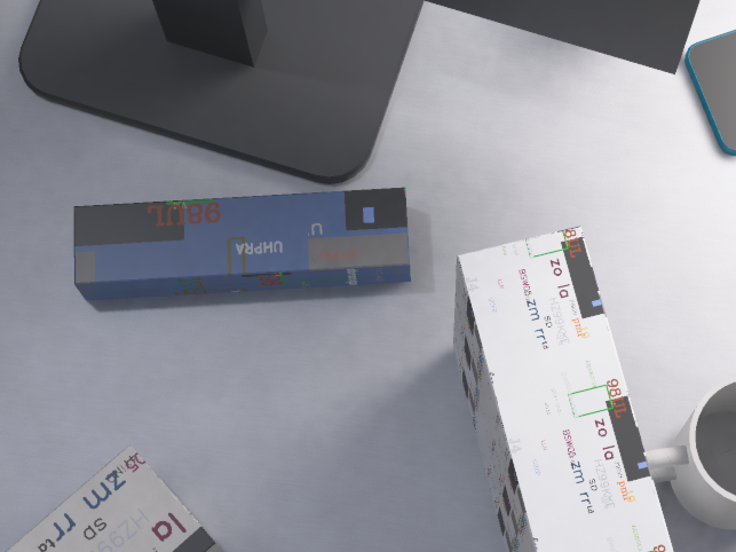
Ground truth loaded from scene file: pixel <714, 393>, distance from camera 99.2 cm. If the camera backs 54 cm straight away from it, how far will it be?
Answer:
153.2 cm
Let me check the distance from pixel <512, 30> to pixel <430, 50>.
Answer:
roughly 5.1 cm
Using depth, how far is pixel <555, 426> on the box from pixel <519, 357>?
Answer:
roughly 3.7 cm
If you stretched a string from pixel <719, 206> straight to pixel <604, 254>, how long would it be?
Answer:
roughly 7.4 cm
